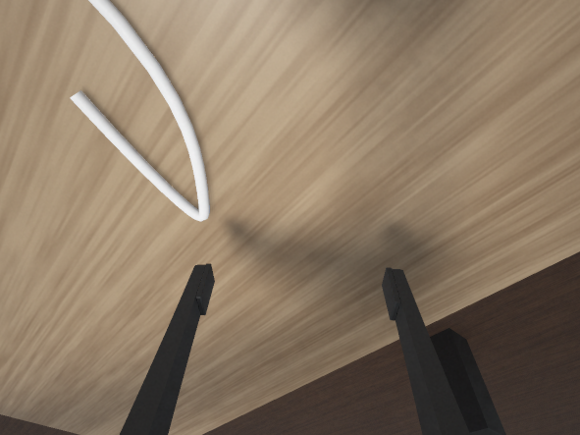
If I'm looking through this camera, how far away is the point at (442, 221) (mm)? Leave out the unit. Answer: 177
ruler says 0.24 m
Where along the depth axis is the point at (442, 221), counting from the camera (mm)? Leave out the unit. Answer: 240
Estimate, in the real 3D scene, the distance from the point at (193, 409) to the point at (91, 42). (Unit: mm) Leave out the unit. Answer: 466
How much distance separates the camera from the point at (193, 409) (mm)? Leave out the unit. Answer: 467
